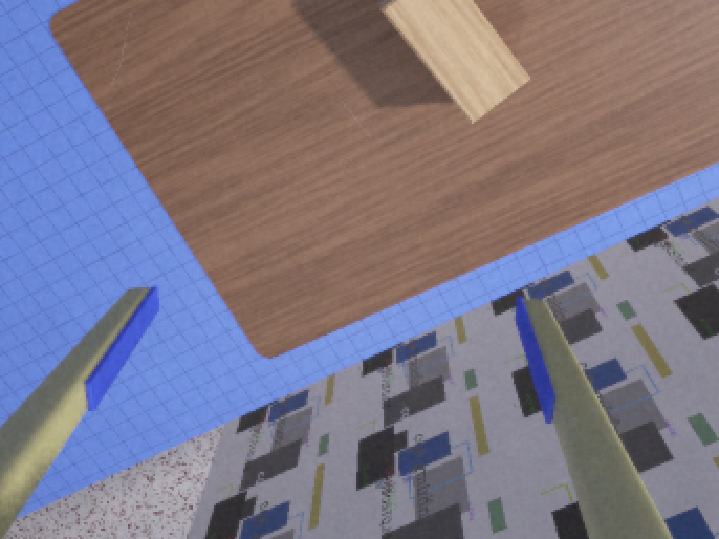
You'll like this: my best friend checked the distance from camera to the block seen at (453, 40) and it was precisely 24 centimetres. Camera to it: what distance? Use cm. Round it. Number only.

24

